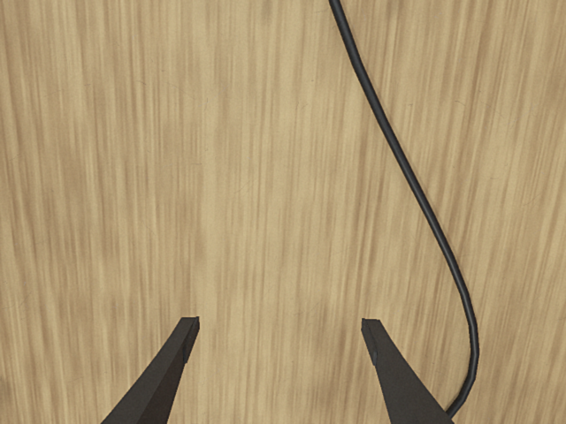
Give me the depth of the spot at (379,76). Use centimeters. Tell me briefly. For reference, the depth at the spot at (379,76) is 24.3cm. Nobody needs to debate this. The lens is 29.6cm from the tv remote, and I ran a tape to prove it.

That's 24.3cm.

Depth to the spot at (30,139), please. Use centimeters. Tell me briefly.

That's 24cm.

